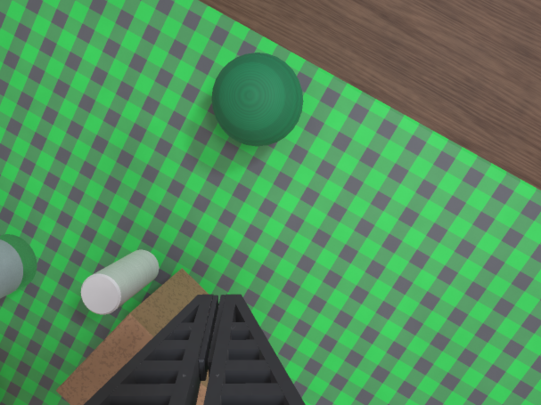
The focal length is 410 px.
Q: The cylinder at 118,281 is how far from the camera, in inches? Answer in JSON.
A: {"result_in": 10}
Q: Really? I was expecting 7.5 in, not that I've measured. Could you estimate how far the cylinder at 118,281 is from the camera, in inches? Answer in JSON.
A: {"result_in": 10}
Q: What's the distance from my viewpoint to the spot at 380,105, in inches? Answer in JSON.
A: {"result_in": 10.8}
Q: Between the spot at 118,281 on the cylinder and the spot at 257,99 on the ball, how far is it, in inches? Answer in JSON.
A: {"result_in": 5.5}
